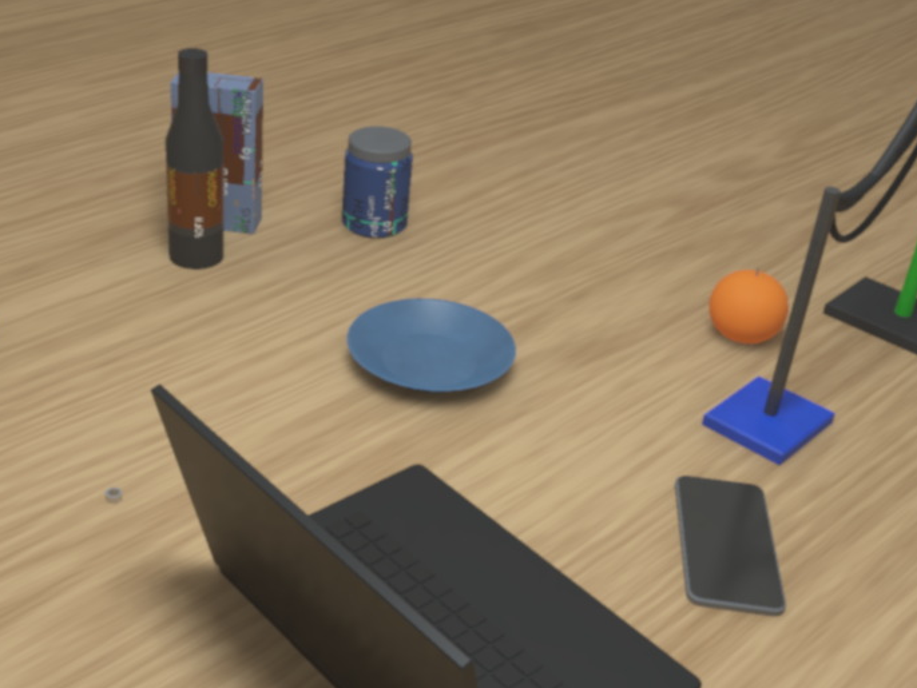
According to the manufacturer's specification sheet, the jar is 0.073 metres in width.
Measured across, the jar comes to 0.073 metres.
